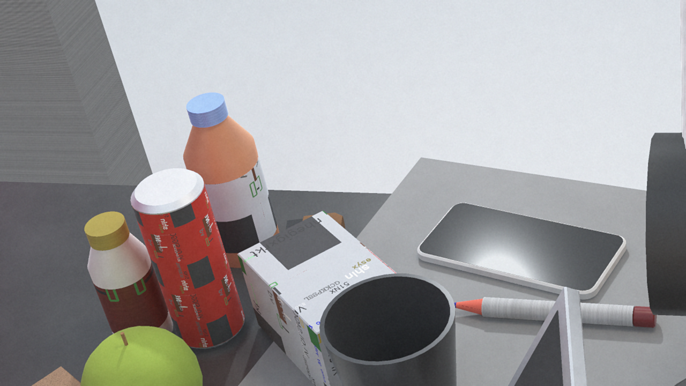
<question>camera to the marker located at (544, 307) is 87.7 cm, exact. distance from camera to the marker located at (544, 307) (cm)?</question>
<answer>87.7</answer>
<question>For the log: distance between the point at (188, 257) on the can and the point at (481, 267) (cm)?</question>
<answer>22</answer>
